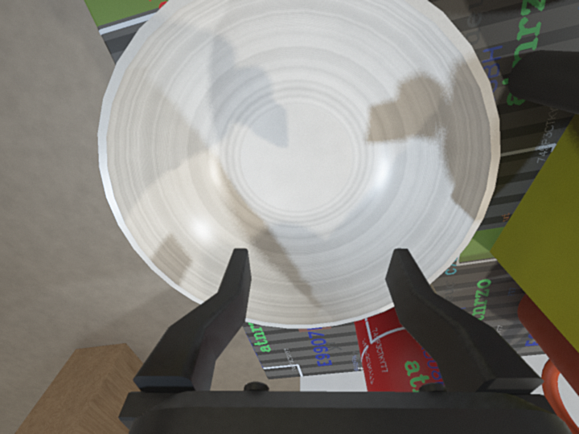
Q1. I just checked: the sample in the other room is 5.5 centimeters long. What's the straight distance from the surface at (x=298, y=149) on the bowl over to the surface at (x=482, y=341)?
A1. roughly 12 centimeters

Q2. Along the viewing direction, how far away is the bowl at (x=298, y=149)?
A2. roughly 16 centimeters

